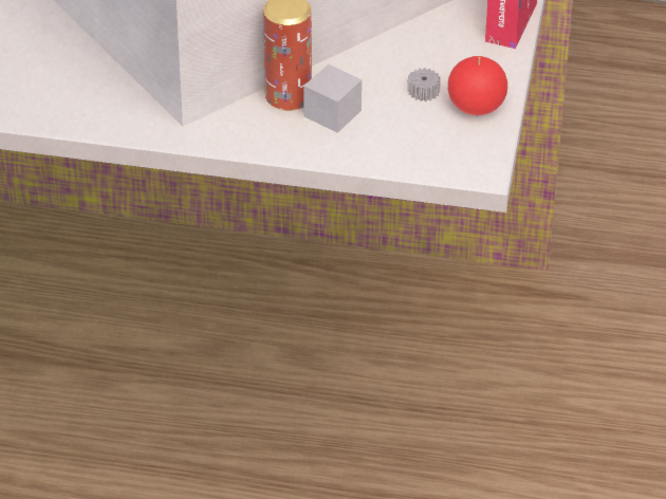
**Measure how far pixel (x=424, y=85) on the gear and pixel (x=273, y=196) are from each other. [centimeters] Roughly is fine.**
116 centimeters

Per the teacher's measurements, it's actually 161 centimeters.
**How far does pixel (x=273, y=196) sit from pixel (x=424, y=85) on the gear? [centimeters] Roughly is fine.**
161 centimeters

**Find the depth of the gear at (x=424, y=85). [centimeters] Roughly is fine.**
389 centimeters

